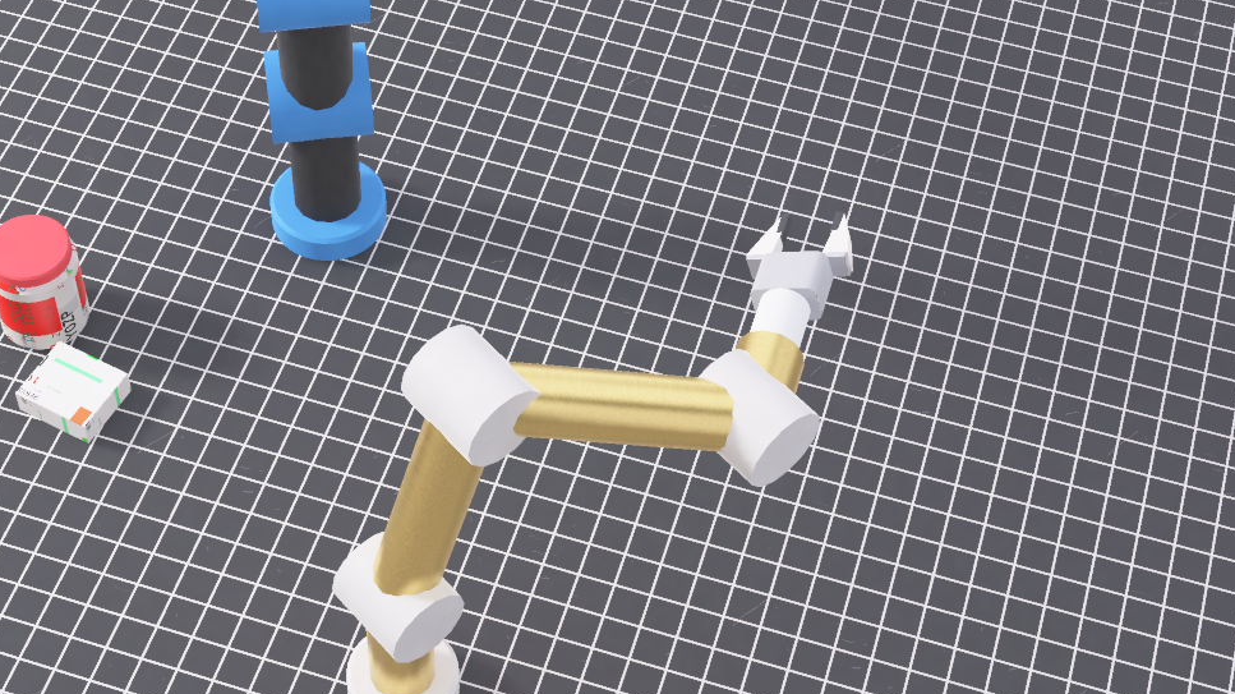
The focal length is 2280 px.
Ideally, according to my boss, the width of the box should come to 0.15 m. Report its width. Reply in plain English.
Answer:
The width of the box is 0.09 m.
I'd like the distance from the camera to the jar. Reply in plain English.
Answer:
The distance from the camera to the jar is 2.14 m.
